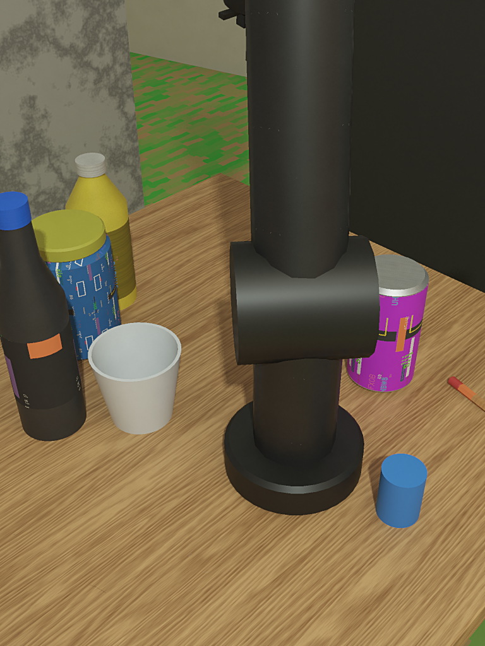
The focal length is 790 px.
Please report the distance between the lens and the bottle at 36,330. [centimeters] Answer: 64.3
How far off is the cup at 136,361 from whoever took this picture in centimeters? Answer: 75
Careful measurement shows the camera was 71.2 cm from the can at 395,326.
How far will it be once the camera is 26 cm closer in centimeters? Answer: 45.2
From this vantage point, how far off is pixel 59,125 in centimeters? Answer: 115.2
